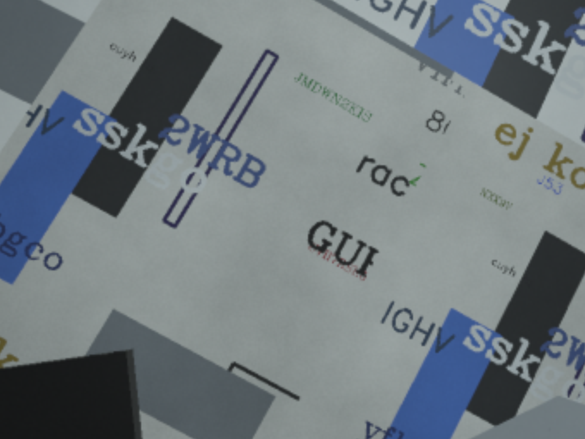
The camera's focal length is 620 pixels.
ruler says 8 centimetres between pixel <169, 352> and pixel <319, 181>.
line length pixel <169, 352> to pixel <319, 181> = 8 centimetres
